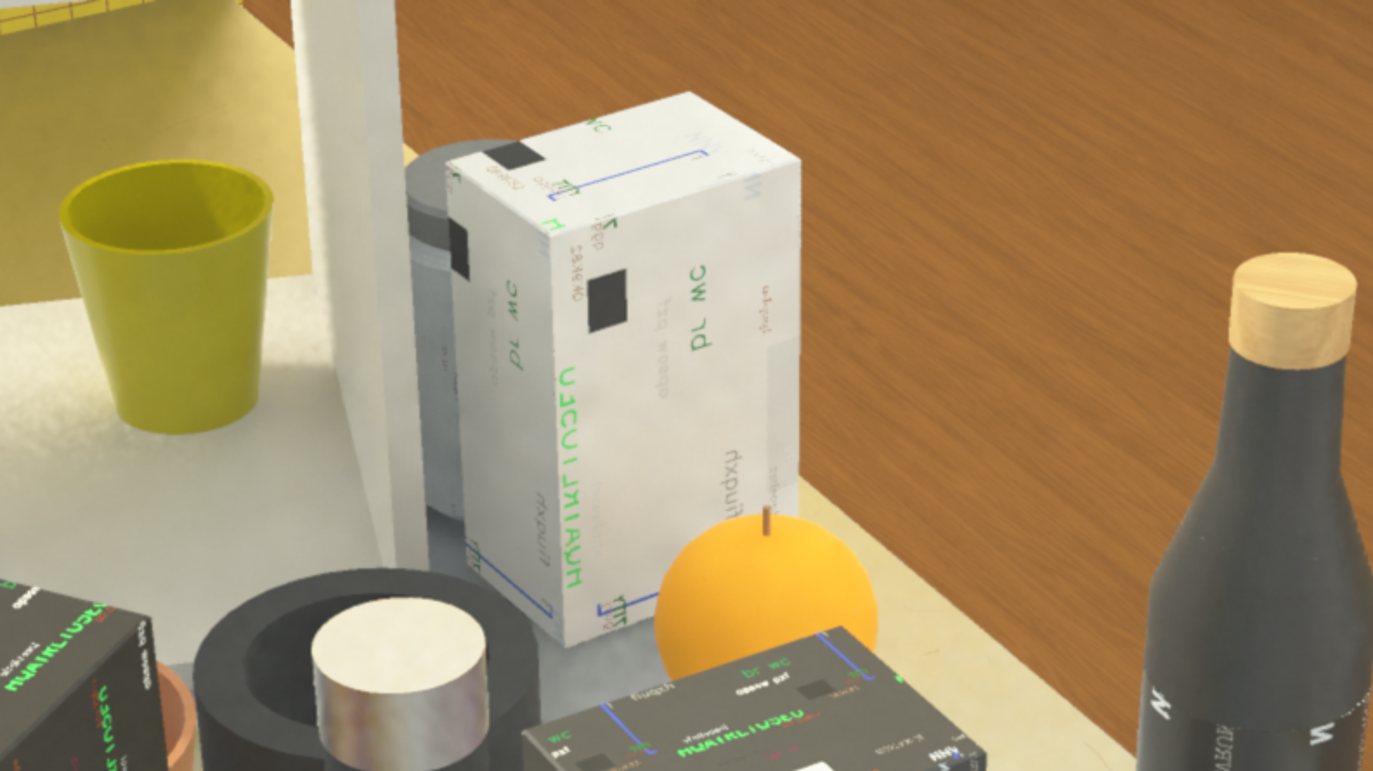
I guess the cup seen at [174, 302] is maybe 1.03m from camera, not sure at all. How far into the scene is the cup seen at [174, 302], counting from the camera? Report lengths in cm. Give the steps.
Real span ≈ 10.2 cm
Edge pixels: (166, 160), (166, 434)
Apparent span = 434 - 160 = 274 px
Focal length ≈ 3400 px
Depth = focal length · real span / apparent span = 3400 · 10.2 / 274 = 126.6 cm
